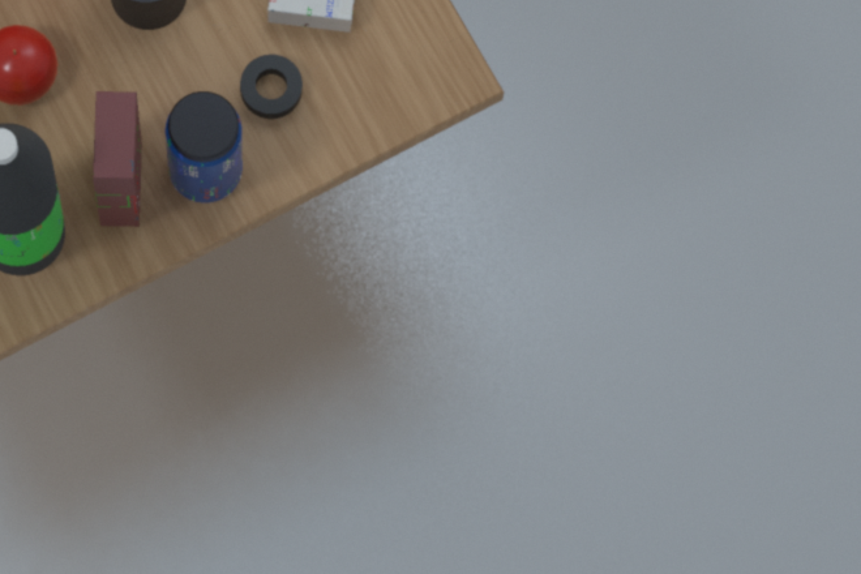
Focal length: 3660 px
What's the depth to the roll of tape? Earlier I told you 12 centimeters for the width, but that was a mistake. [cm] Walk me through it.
Actual size ≈ 6.1 cm
Opposite edges: (240, 86), (302, 86)
Apparent size = 302 - 240 = 62 px
Distance = focal length × actual size / apparent size = 3660 × 6.1 / 62 = 360.1 cm
